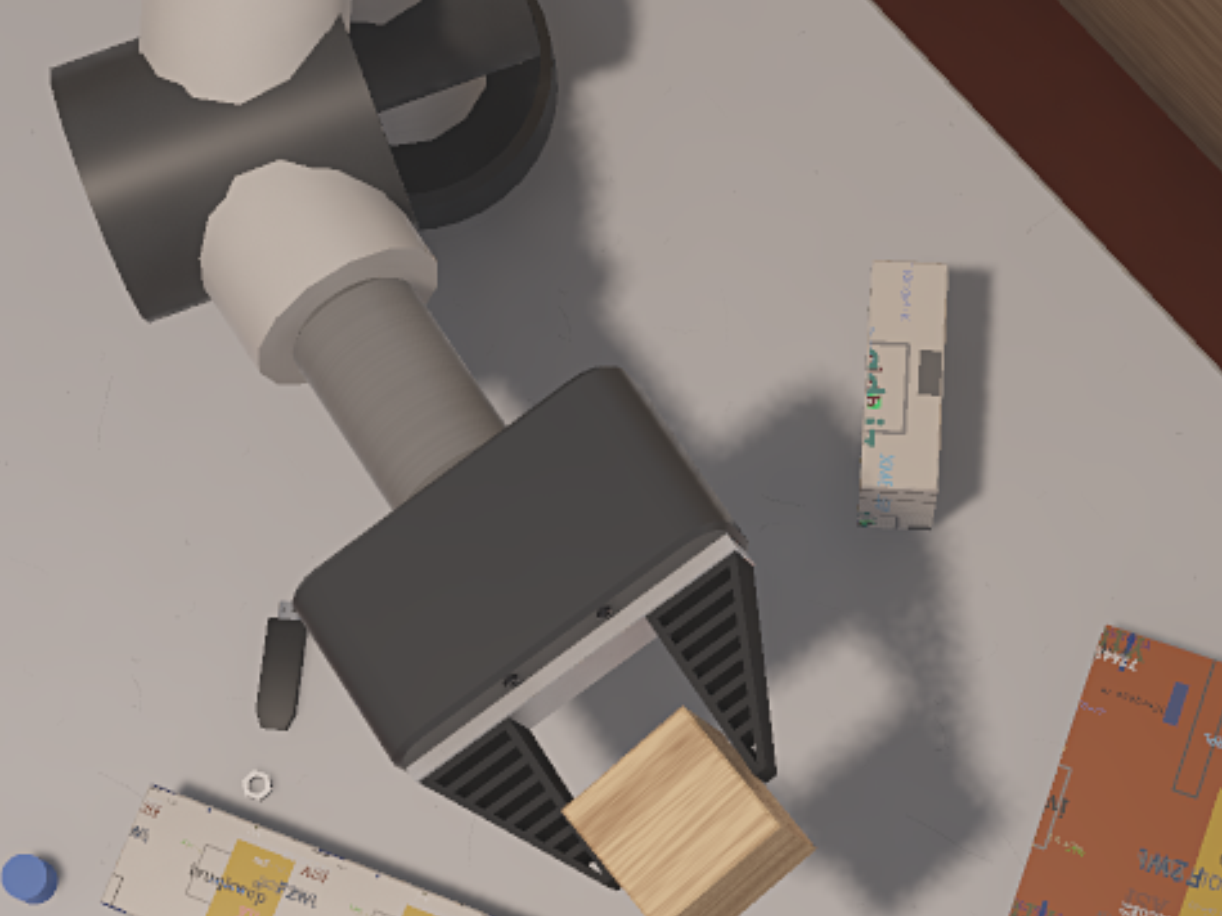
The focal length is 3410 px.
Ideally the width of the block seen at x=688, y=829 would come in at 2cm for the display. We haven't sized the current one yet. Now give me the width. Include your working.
Distance ≈ 97.3 cm
Endpoints: (622, 886), (751, 775)
Size in pixels = sqrt((751 - 622)^2 + (886 - 775)^2) = 170 px
Actual size = distance * size in pixels / focal length = 97.3 * 170 / 3410 = 4.9 cm
